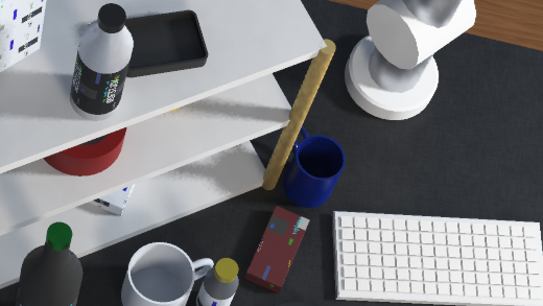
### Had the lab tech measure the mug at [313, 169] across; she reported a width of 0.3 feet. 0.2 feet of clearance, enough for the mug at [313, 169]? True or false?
False.

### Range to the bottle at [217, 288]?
About 10.1 feet.

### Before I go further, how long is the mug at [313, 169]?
About 0.5 feet.

